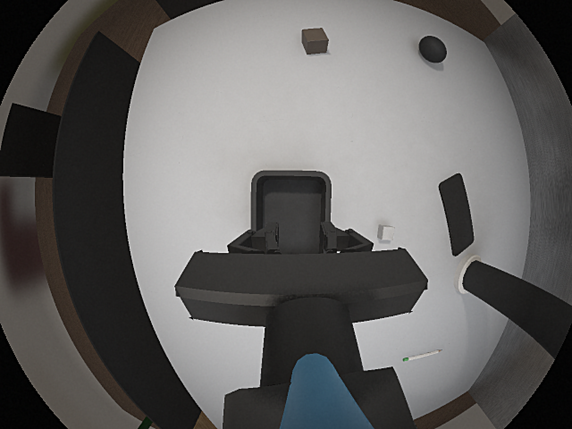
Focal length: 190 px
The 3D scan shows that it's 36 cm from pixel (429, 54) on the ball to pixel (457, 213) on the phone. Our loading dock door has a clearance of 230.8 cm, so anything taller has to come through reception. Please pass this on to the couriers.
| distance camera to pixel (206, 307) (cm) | 9.4 |
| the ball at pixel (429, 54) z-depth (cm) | 22.8 |
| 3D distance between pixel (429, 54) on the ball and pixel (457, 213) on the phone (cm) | 36 |
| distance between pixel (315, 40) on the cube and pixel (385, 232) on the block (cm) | 36.6 |
